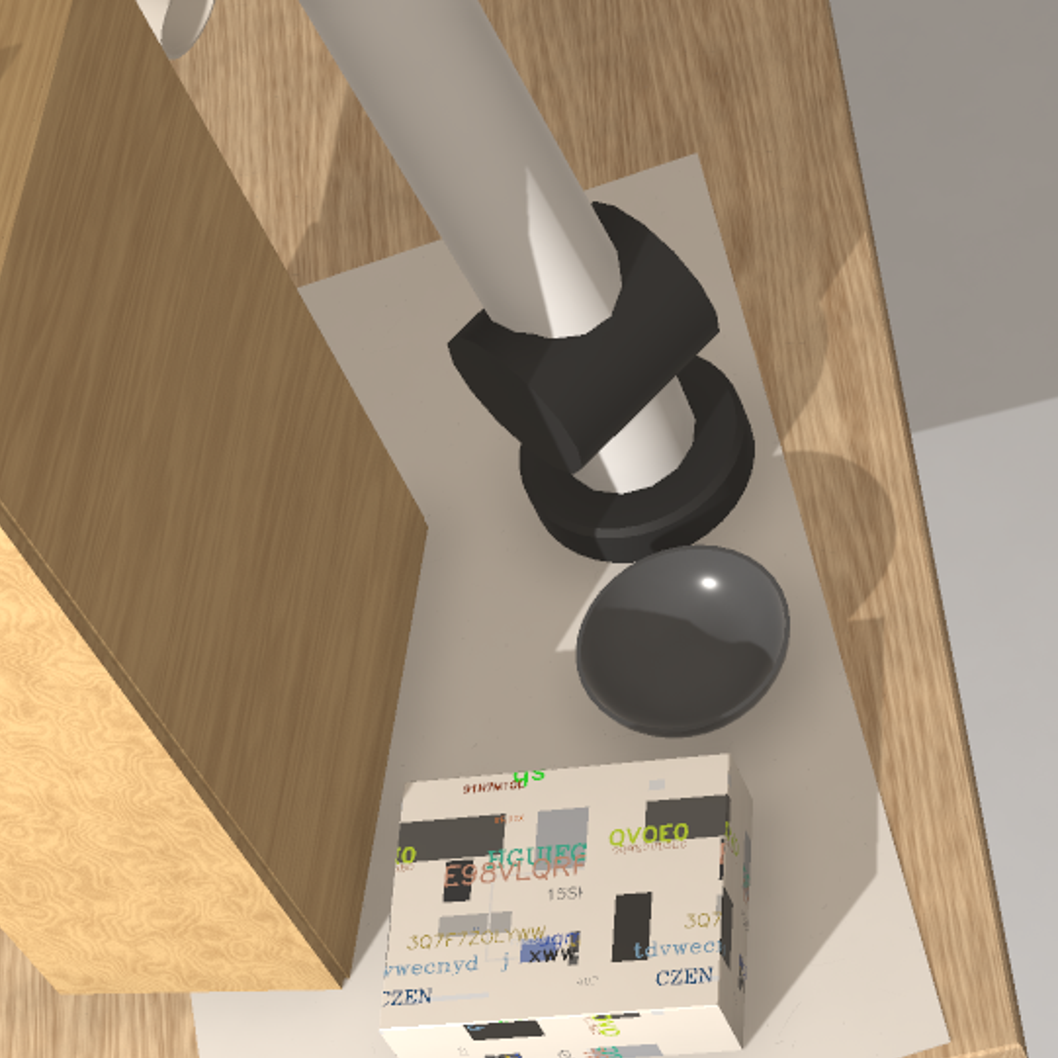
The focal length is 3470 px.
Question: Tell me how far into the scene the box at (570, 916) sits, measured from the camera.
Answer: About 6.2 feet

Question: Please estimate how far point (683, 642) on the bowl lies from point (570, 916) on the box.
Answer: About 0.7 feet

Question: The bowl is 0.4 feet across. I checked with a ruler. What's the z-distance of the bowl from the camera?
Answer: About 6.6 feet

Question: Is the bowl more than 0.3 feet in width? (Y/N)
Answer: Y

